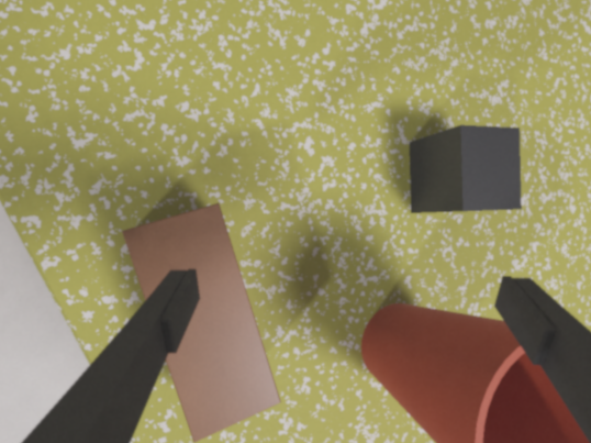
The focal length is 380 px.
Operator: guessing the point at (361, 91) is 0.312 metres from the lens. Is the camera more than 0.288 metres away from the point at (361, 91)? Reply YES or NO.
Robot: NO.
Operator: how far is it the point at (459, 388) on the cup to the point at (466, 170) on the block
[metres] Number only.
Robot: 0.101
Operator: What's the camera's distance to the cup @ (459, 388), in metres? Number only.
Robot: 0.132
